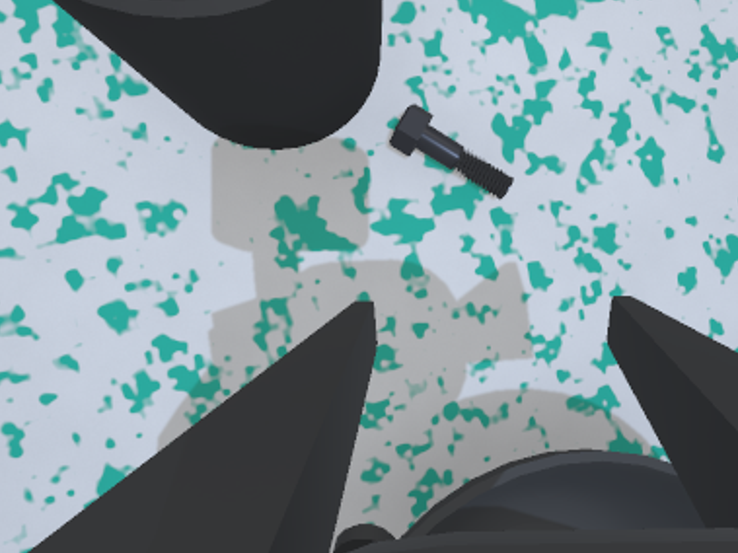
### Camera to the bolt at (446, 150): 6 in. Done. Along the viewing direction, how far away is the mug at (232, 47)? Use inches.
4 in

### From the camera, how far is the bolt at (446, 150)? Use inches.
6 in

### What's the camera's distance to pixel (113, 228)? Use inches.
7 in

